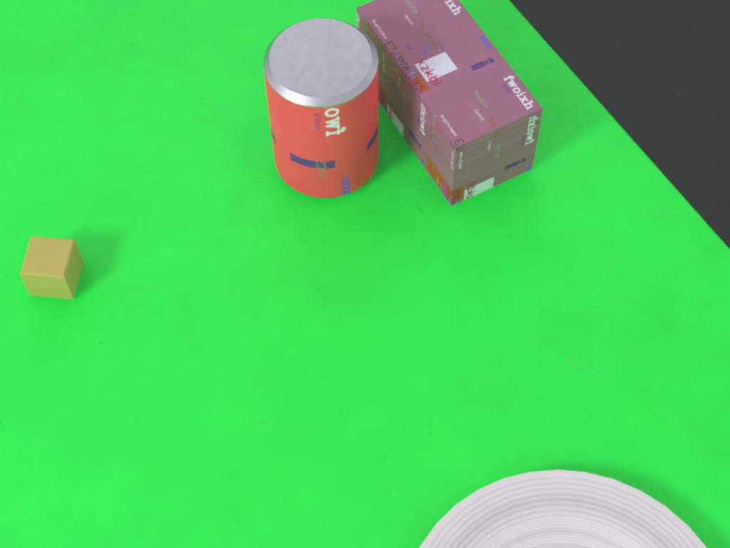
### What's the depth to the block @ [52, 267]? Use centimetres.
Around 81.8 cm.

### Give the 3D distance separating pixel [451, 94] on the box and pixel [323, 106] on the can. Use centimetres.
Around 9.9 cm.

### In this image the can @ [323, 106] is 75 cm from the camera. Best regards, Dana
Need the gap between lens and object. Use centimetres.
75 cm.

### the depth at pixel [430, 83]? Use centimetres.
Around 80.3 cm.

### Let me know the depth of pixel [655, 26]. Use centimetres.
Around 196.3 cm.

